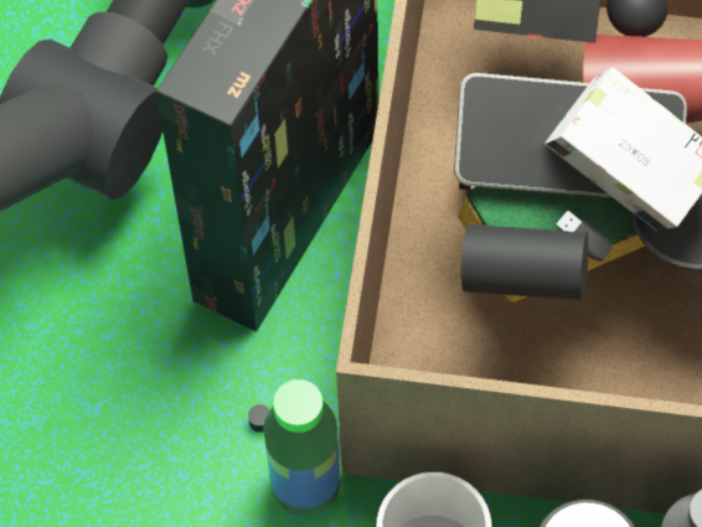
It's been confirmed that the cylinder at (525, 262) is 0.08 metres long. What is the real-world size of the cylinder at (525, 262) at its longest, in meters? The answer is 0.08 metres.
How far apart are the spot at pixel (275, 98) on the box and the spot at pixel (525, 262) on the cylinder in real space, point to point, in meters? 0.19 metres
